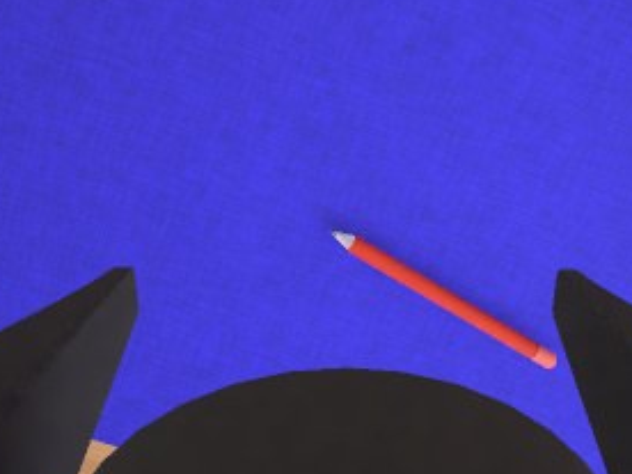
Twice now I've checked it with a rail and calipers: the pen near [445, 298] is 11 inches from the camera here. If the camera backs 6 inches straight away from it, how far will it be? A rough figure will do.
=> It works out to 17 inches.
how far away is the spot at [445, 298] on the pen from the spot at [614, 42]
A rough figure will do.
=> It comes to 4 inches.
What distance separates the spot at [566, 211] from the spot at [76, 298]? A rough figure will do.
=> I get 8 inches.
